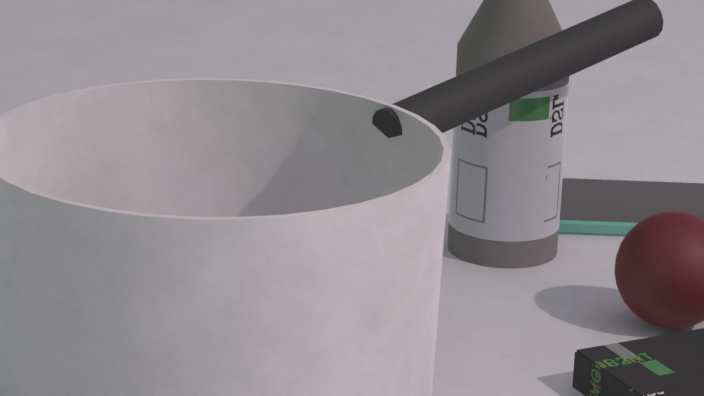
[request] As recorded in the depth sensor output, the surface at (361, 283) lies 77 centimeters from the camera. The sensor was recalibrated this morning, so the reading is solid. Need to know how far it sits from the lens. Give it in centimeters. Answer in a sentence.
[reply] The surface at (361, 283) sits 77 centimeters from the camera.
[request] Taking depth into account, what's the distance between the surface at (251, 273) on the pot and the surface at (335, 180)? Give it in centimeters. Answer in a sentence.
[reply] The 3D distance between the surface at (251, 273) on the pot and the surface at (335, 180) comes to 18.1 centimeters.
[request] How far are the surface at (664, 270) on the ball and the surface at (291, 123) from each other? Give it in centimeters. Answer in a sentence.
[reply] A string stretched from the surface at (664, 270) on the ball to the surface at (291, 123) would measure 18.8 centimeters.
